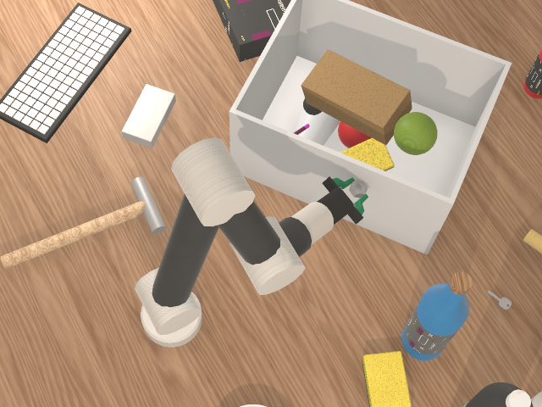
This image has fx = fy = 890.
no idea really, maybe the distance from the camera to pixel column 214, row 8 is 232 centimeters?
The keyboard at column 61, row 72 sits 176 centimeters from the camera.
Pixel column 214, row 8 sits 185 centimeters from the camera.
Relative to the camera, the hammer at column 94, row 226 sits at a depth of 161 centimeters.
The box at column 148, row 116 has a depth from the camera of 170 centimeters.
